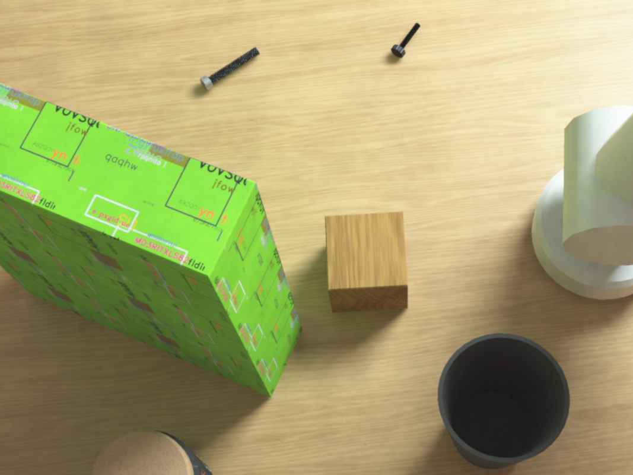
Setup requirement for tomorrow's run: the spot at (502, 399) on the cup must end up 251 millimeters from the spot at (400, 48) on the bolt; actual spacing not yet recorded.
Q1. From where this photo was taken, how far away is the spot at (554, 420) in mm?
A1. 737 mm

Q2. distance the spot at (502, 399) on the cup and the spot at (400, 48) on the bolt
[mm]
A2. 299 mm

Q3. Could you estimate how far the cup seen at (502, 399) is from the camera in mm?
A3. 827 mm

